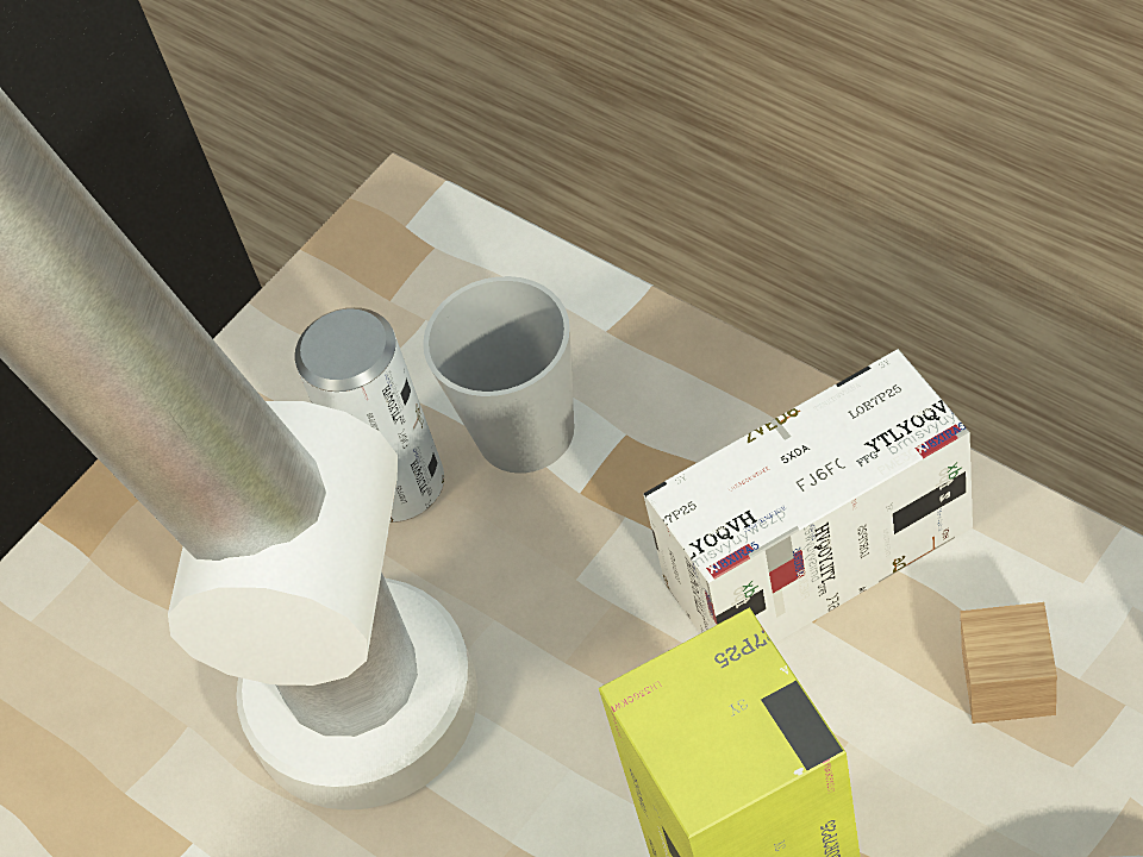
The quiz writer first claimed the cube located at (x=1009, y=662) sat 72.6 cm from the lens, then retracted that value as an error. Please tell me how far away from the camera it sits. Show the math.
Physical size ≈ 4.2 cm
Opposite edges: (965, 667), (1052, 658)
Size in pixels = √((1052 − 965)² + (667 − 658)²) = 87 px
Focal length ≈ 2360 px
Depth = focal length × physical size / size in pixels = 2360 × 4.2 / 87 = 113.9 cm
